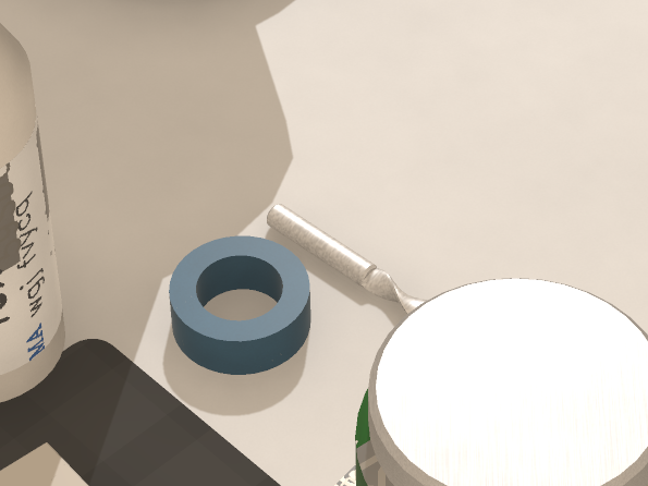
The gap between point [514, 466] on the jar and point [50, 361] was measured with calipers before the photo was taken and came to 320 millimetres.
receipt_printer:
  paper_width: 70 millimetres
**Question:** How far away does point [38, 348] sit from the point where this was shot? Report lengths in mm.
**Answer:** 900

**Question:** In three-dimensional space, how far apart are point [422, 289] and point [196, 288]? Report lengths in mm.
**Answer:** 77

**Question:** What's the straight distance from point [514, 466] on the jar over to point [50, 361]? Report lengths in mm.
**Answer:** 320

